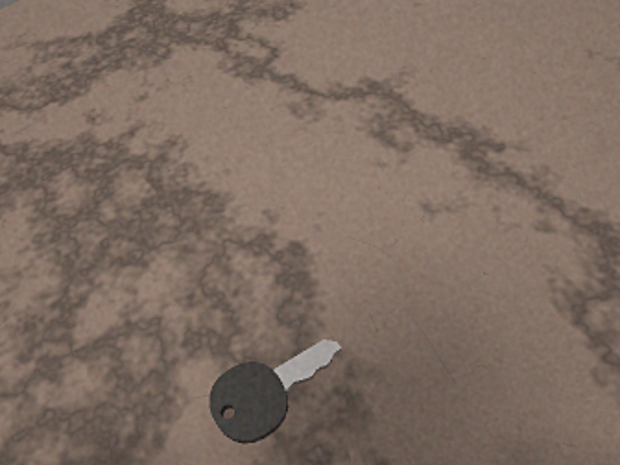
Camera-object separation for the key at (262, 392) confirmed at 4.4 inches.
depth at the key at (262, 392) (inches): 4.4
